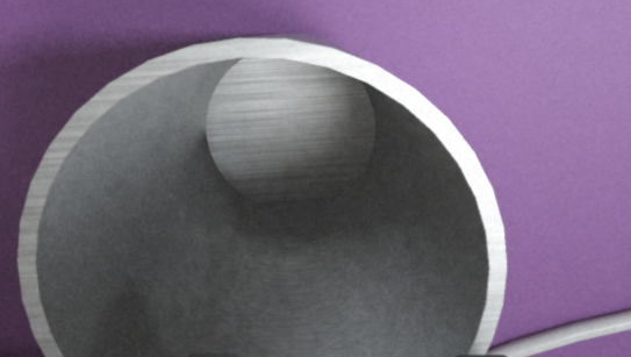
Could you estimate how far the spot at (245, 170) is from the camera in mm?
About 234 millimetres from the camera.

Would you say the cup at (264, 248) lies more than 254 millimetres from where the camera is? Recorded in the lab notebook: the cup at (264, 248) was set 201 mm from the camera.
no

